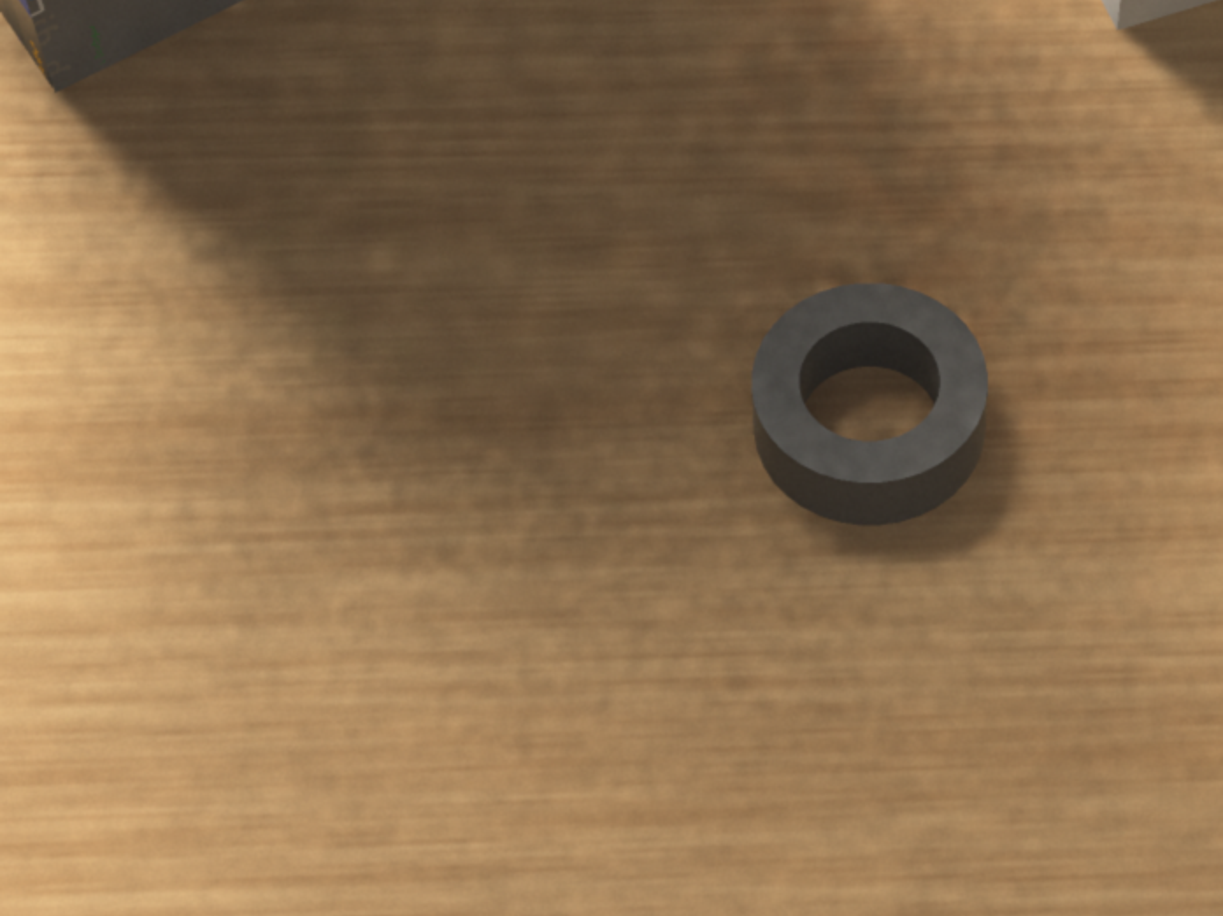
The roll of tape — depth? About 0.816 m.
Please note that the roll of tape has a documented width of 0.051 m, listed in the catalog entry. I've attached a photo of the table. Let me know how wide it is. You said it's 0.051 m.
